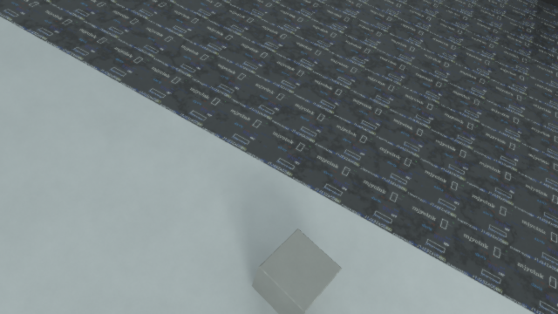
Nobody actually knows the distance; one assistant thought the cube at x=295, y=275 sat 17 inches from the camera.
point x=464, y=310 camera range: 11 inches
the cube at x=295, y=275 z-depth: 9 inches
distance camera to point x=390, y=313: 11 inches
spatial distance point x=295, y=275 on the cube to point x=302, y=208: 3 inches
